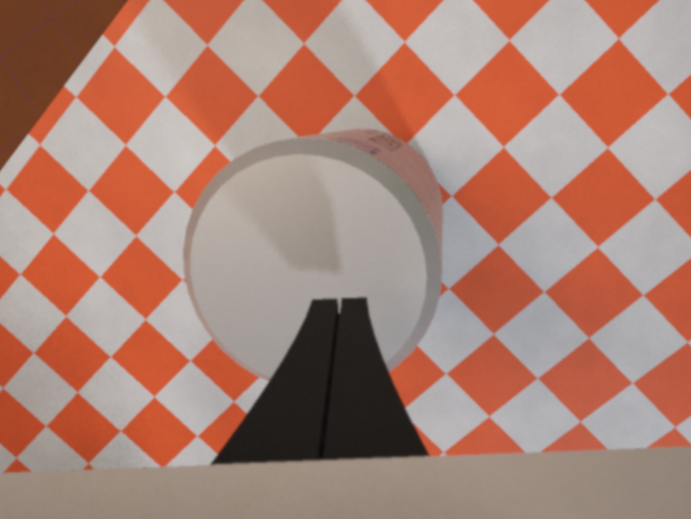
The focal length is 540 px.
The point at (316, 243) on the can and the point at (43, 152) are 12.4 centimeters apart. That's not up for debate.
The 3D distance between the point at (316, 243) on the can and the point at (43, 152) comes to 12.4 centimeters.
